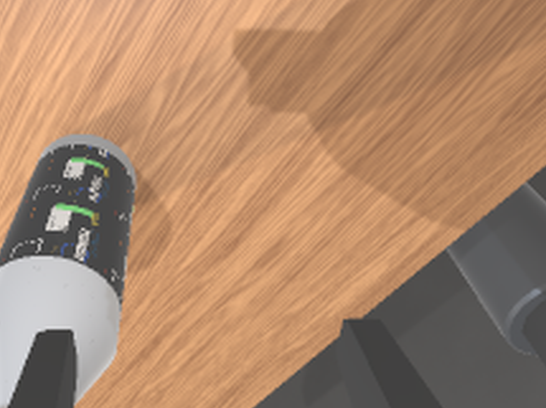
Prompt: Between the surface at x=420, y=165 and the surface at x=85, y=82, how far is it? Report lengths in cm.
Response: I get 22.2 centimetres.

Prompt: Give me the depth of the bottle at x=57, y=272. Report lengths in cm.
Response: 21.8 centimetres from the camera.

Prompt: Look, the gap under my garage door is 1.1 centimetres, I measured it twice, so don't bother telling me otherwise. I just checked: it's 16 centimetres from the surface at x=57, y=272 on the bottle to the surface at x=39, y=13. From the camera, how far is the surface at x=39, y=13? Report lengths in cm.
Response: 29.5 centimetres from the camera.

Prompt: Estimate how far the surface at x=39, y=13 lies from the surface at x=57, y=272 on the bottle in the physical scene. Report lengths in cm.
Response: 16 centimetres

